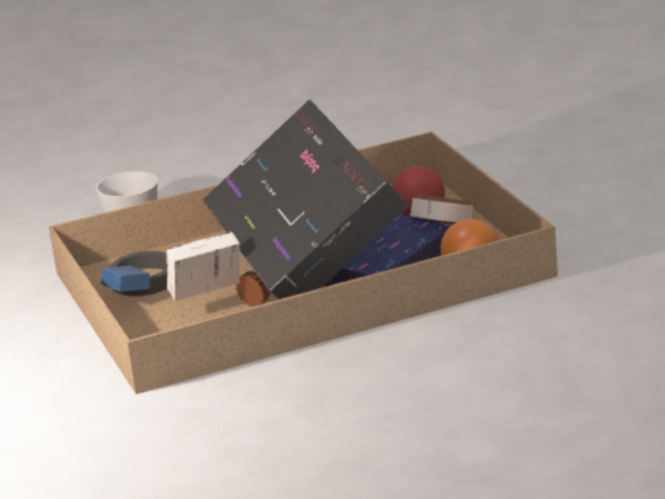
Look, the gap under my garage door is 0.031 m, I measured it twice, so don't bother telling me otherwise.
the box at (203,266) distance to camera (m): 2.6
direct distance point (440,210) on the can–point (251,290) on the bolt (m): 0.3
